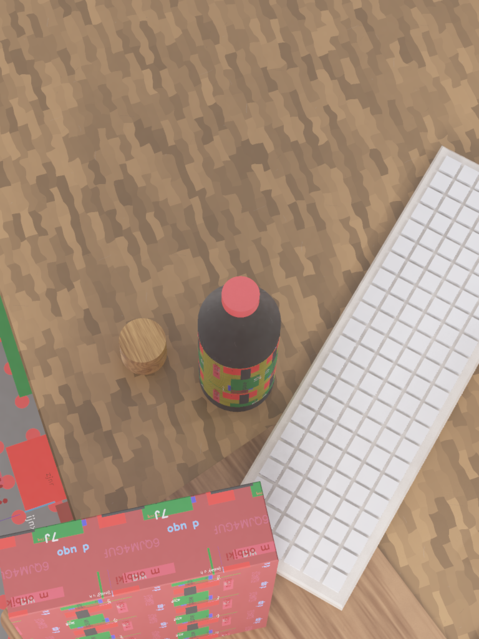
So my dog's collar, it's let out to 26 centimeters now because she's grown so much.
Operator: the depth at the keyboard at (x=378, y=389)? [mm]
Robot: 1427
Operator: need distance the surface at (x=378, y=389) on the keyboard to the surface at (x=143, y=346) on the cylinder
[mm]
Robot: 214
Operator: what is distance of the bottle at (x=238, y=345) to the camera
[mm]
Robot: 1291
